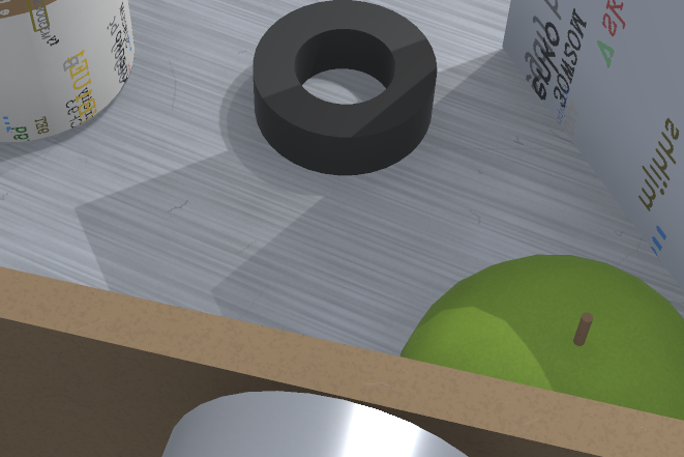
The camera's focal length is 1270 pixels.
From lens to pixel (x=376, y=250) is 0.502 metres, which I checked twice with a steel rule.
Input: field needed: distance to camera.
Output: 0.502 metres
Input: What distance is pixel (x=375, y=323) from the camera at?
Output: 0.483 metres
